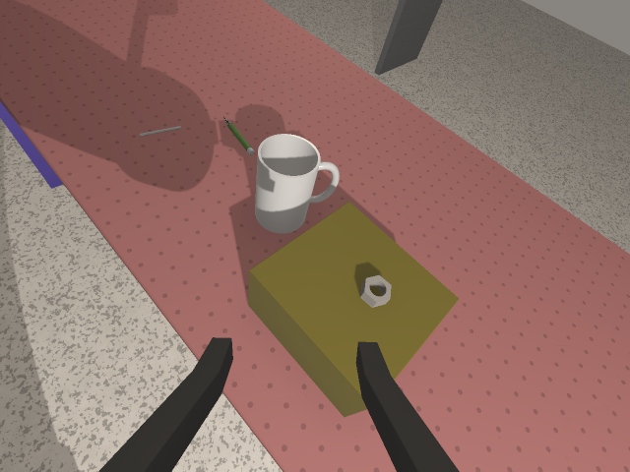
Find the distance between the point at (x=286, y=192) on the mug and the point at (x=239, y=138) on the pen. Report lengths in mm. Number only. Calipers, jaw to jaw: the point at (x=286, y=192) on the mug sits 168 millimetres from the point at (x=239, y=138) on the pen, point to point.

168

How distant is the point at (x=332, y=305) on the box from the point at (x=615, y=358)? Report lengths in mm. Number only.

347

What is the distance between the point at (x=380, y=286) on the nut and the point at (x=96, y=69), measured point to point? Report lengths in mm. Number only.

506

